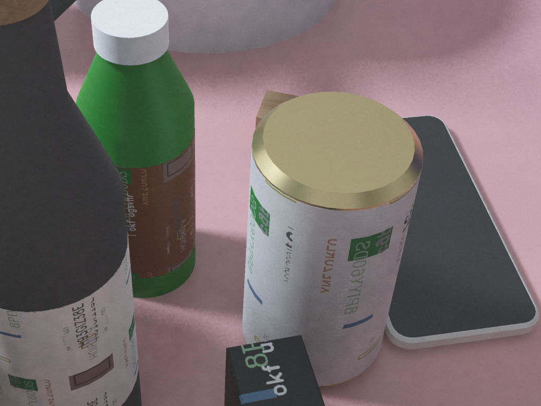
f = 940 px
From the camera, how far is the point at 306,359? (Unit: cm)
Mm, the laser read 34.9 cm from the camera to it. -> 34.9 cm.
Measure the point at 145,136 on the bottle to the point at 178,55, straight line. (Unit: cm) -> 21.9 cm.
